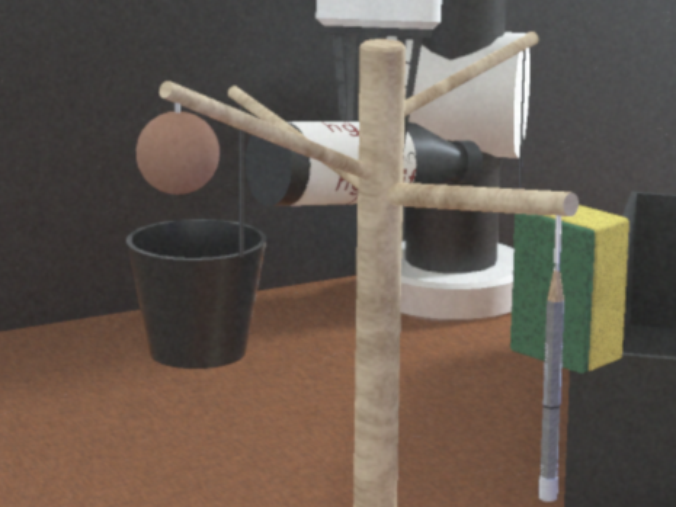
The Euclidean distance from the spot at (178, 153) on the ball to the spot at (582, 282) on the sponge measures 31.9cm.
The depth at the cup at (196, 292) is 140.8cm.
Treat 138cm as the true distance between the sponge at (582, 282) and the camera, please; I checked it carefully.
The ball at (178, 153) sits 116.9cm from the camera.
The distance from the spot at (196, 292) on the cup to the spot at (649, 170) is 88.7cm.
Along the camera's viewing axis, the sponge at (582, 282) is 138cm out.
